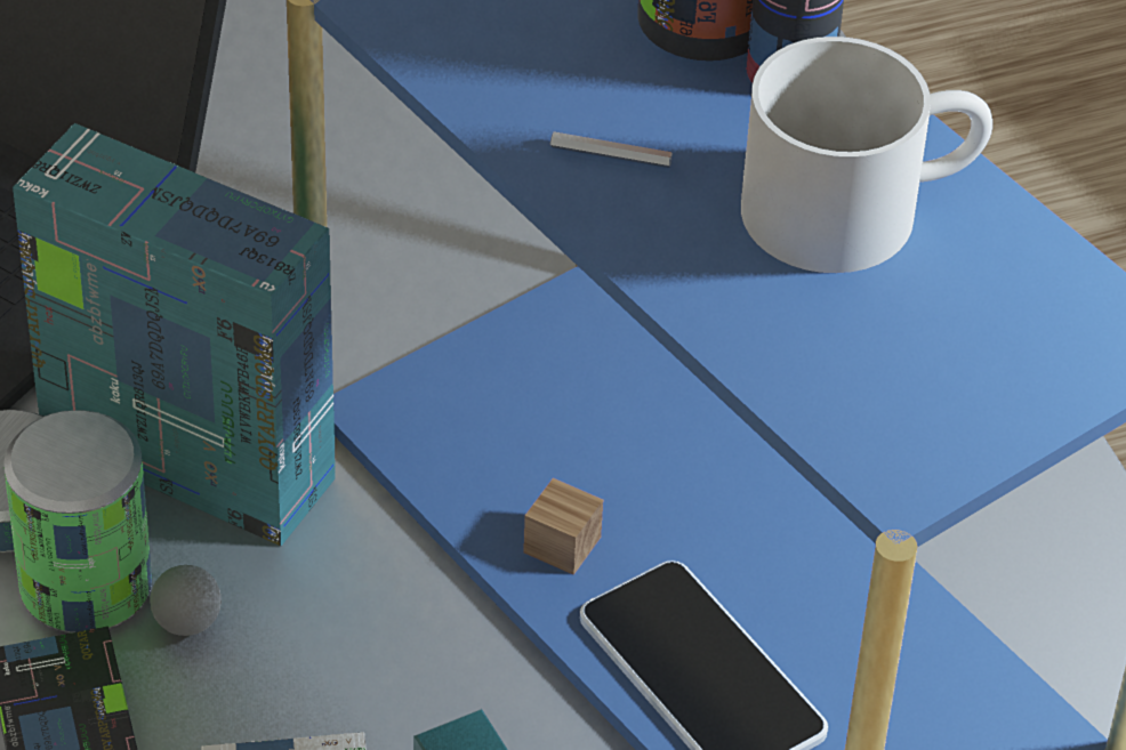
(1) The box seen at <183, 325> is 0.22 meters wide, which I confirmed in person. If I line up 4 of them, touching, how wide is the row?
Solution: 0.88 meters.
